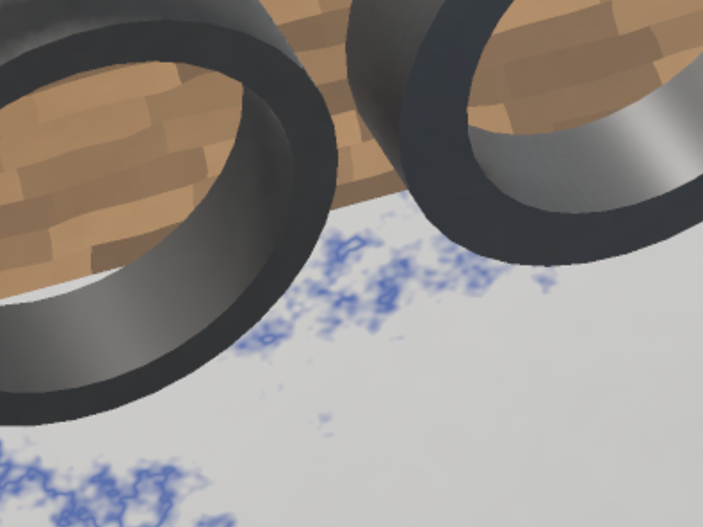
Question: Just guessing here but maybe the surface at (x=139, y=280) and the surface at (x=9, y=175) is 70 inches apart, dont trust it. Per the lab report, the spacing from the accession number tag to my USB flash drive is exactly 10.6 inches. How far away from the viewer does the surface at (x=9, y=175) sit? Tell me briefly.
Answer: 68.1 inches or so.

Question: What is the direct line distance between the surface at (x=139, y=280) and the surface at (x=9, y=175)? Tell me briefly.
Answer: I'd say 47.8 inches.

